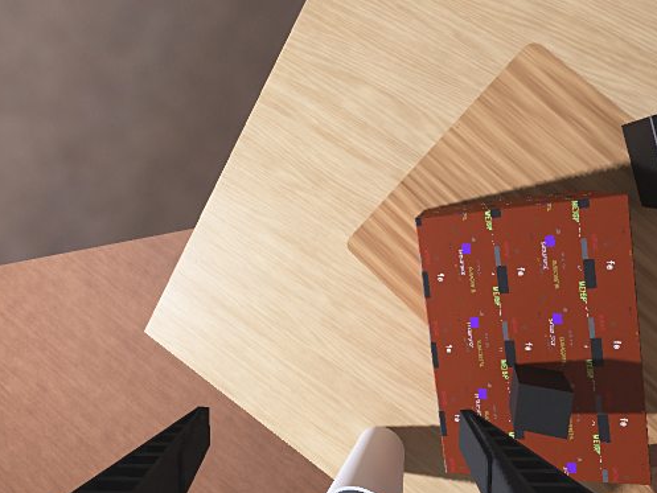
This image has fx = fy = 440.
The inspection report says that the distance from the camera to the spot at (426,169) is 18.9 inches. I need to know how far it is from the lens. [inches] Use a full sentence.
The camera is separated from the spot at (426,169) by 18.9 inches.

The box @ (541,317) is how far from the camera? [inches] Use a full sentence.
The distance between the lens and the box @ (541,317) is 14.3 inches.

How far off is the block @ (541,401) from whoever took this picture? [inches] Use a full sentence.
Relative to the camera, the block @ (541,401) sits at a depth of 13.2 inches.

